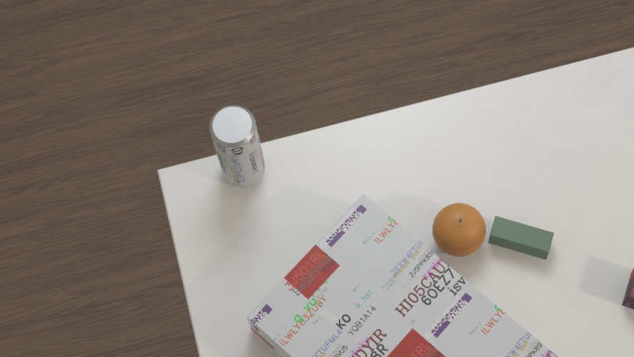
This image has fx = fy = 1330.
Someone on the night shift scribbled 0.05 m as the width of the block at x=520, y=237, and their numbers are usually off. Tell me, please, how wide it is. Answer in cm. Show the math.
Distance from the camera ≈ 156.7 cm
Opposite edges: (517, 250), (524, 224)
Size in the image = sqrt((524 - 517)^2 + (250 - 224)^2) = 27 px
Actual size = distance from the camera * size in the image / focal length = 156.7 * 27 / 1330 = 3.2 cm
